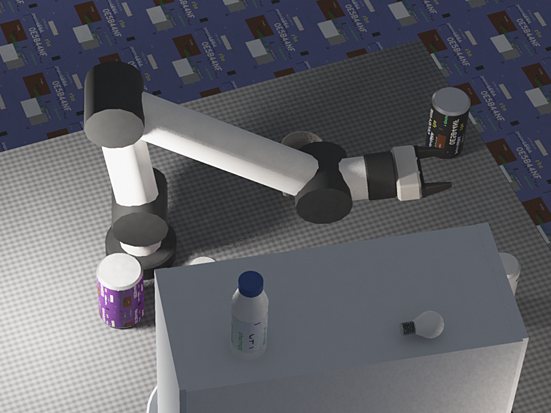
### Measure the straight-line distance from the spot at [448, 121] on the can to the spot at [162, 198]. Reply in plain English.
Just about 0.53 meters.

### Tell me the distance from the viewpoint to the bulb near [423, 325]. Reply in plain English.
Roughly 2.31 meters from the viewpoint.

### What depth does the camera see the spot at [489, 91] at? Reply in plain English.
Depth: 4.39 meters.

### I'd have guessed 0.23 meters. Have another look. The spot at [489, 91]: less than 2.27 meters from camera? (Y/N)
N

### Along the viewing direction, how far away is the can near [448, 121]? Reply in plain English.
It's 3.18 meters away.

